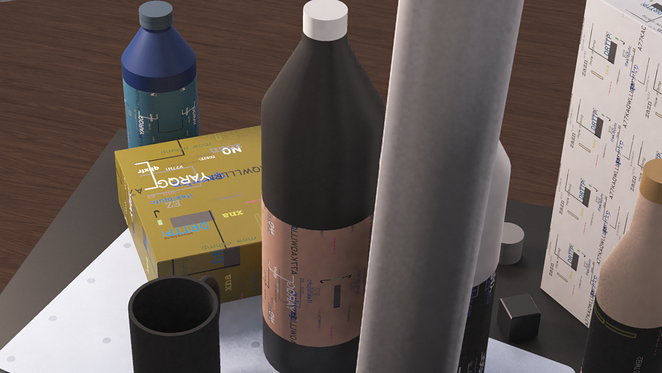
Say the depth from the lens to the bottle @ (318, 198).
About 92.8 centimeters.
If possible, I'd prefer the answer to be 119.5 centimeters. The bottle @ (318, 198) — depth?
About 92.8 centimeters.
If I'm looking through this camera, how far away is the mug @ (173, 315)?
About 100.3 centimeters.
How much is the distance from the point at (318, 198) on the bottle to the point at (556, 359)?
About 27.3 centimeters.
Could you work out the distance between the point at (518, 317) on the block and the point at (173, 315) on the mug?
About 28.1 centimeters.
